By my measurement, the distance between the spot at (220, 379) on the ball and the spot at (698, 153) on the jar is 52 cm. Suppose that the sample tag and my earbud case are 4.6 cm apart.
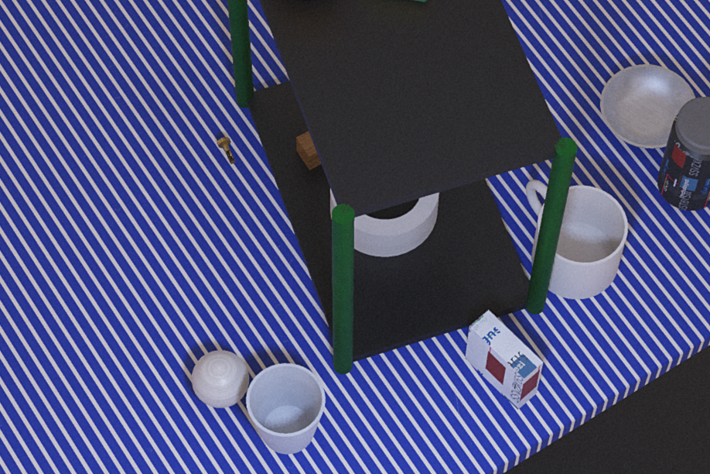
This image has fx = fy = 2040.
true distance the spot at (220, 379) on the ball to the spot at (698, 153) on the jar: 52 cm
